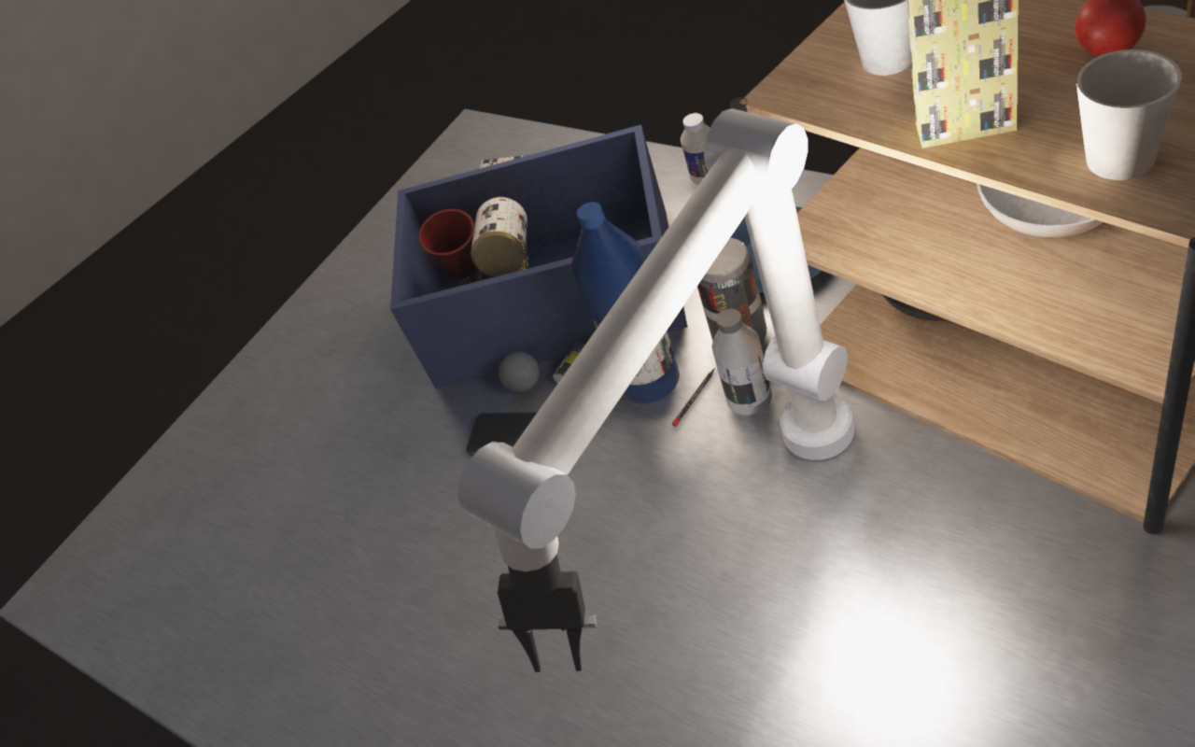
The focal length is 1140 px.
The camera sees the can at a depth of 1.55 metres.
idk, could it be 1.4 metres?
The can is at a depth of 1.55 metres.
